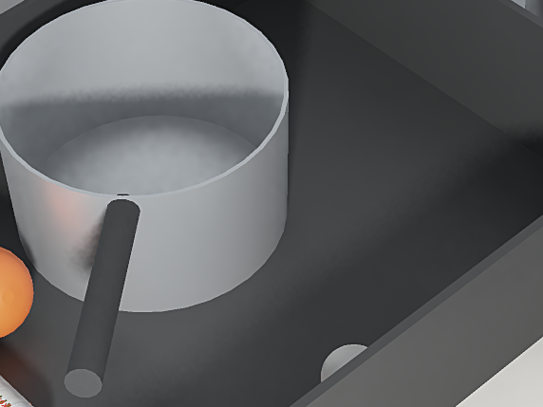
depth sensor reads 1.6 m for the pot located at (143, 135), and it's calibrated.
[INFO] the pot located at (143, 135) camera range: 1.6 m
